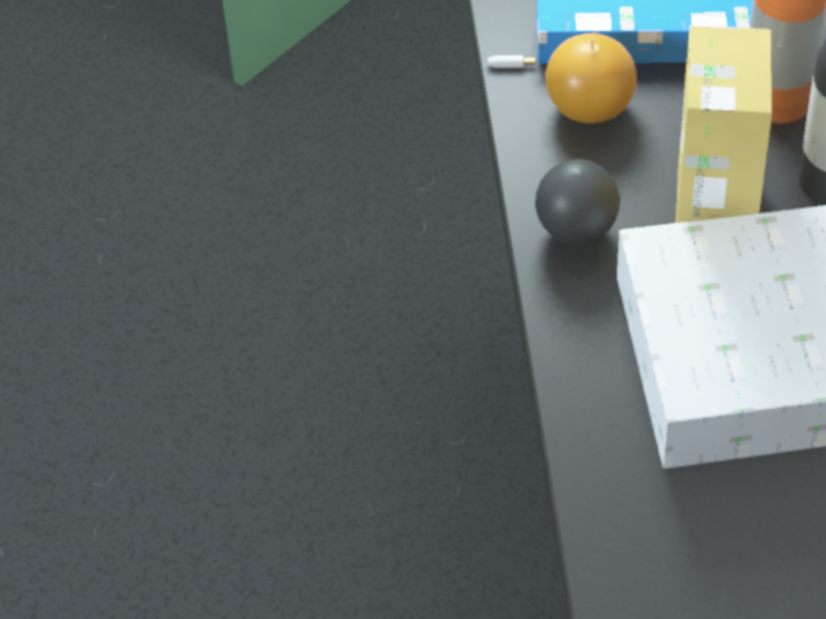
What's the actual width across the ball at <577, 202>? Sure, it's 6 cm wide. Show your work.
Actual size: about 6.0 cm (from the question)
There's nothing to calculate: the width is 6.0 cm.
